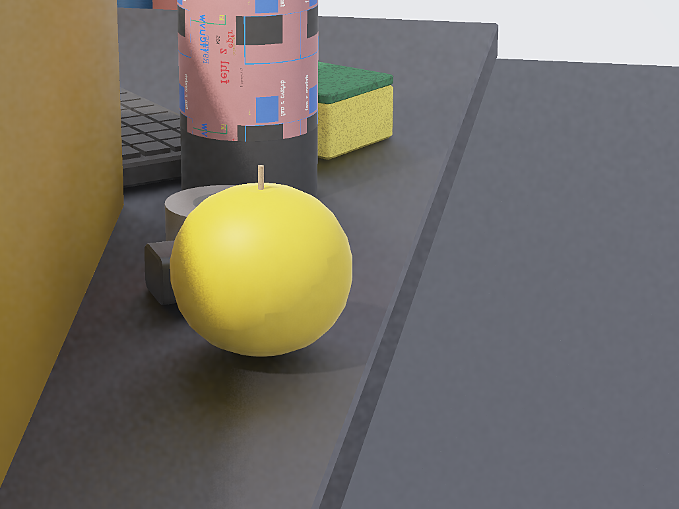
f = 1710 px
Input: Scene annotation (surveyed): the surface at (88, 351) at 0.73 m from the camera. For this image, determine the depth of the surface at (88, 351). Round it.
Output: 0.73 m
